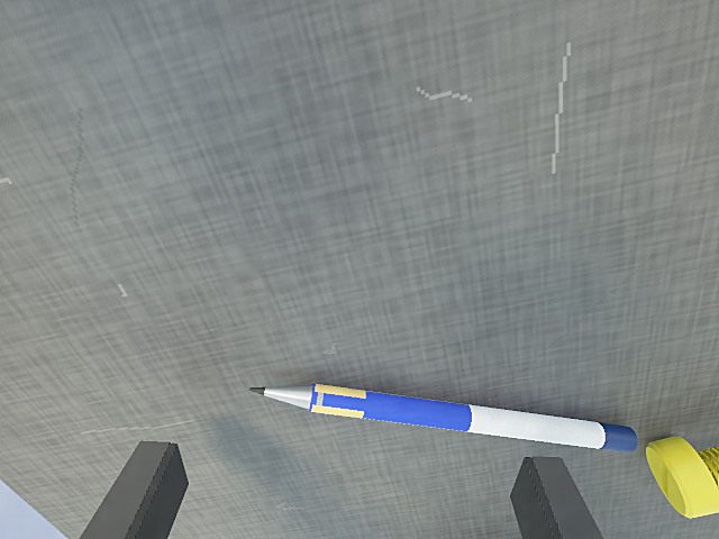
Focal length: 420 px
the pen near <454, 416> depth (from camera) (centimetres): 12.7
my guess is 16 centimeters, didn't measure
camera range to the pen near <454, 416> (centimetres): 12.7
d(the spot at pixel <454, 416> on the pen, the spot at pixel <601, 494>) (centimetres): 8.4
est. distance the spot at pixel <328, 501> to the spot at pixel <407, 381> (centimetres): 6.8
